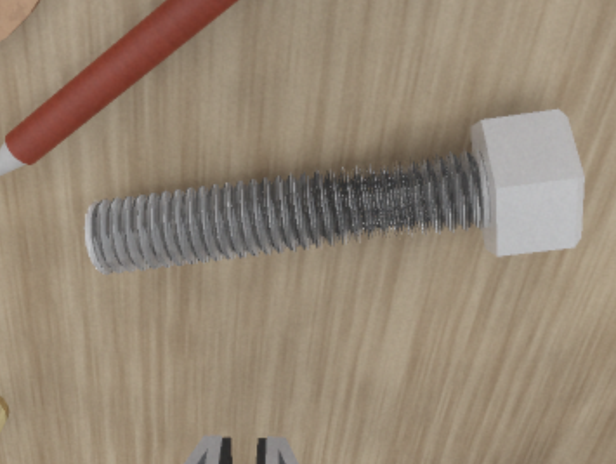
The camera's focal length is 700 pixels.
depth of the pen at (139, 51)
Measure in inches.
6.2

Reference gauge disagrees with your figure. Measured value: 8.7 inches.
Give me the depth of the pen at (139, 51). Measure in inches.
8.7

